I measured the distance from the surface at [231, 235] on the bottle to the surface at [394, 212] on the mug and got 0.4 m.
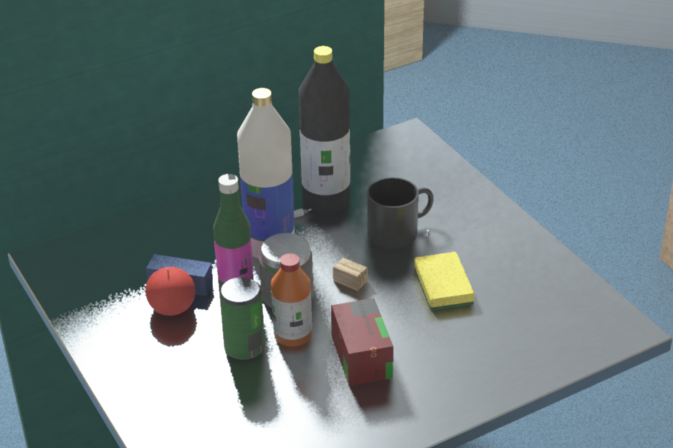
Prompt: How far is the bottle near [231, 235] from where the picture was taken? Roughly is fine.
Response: The bottle near [231, 235] is at a depth of 2.8 m.

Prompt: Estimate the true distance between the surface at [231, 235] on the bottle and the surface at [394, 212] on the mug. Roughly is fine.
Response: In the real scene, the surface at [231, 235] on the bottle and the surface at [394, 212] on the mug are separated by 0.4 m, point to point.

